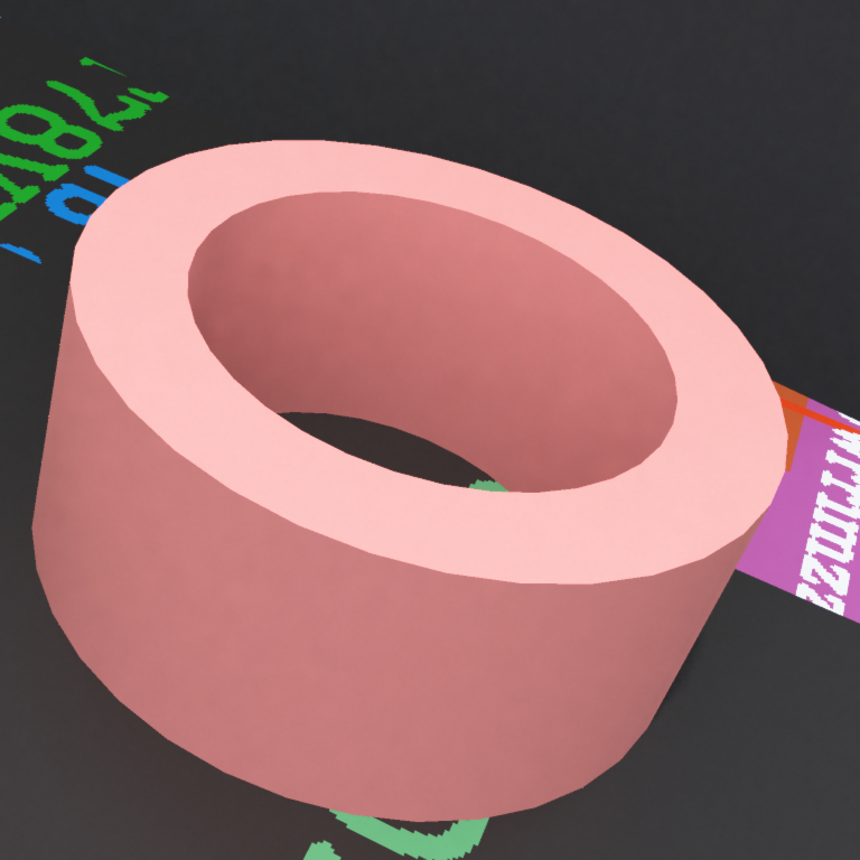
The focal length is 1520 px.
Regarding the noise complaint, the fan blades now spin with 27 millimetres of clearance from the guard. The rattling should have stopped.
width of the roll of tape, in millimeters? 100 millimetres.
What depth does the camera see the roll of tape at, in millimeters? 188 millimetres.
